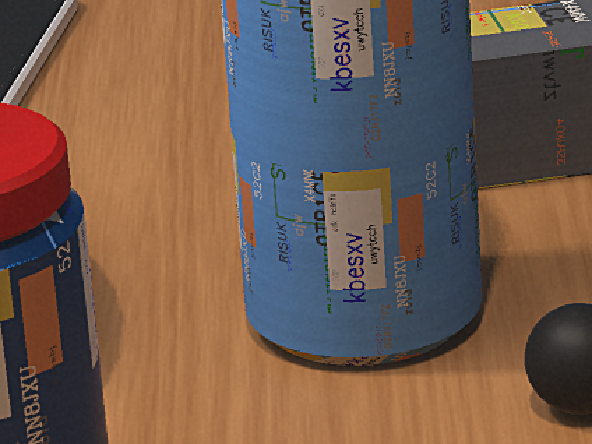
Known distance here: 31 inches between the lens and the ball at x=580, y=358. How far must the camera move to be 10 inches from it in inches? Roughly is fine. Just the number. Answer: 21
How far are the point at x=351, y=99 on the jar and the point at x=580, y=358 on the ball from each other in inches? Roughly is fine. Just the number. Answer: 4
